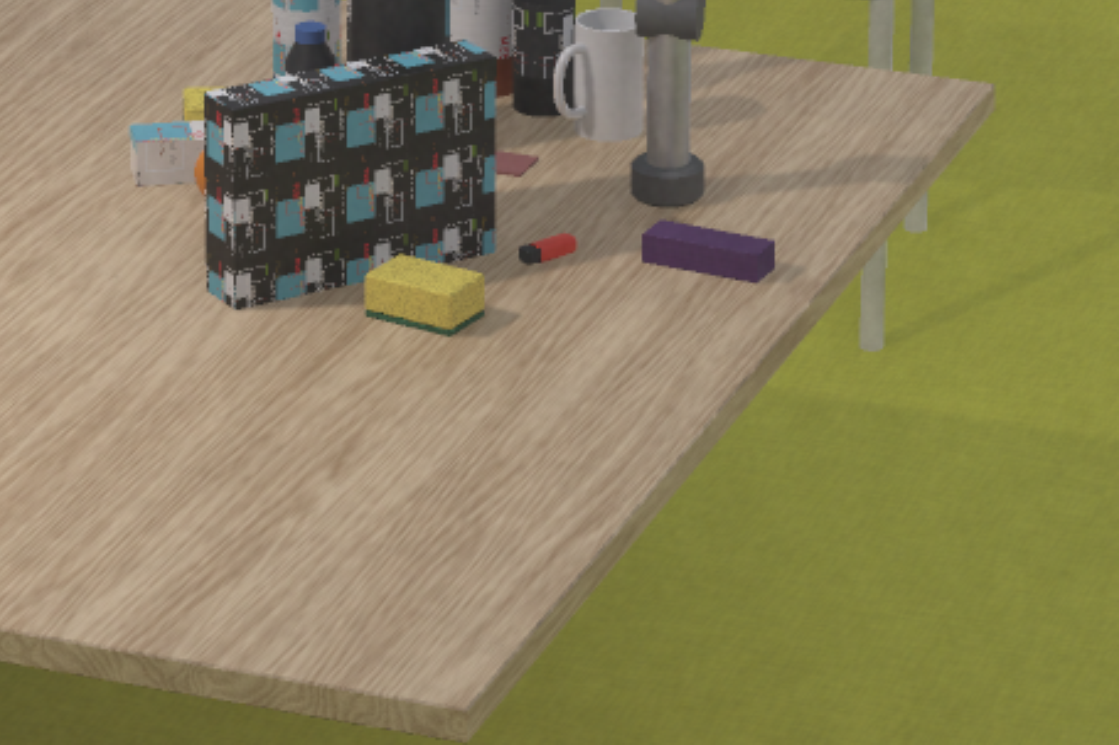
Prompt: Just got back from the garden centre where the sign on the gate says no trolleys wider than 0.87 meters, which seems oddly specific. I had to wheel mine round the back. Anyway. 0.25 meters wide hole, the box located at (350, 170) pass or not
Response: yes

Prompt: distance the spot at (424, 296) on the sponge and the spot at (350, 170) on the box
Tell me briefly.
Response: Around 0.15 meters.

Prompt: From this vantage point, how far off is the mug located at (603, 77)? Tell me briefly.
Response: 5.52 meters, roughly.

